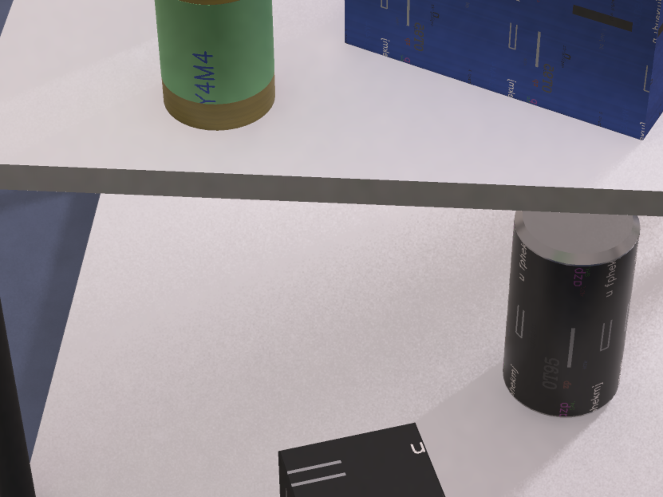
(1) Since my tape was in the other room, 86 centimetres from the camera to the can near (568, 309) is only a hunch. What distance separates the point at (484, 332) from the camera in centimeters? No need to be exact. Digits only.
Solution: 106
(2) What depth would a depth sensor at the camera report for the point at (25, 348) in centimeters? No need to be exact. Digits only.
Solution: 107
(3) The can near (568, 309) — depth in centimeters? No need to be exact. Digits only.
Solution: 95
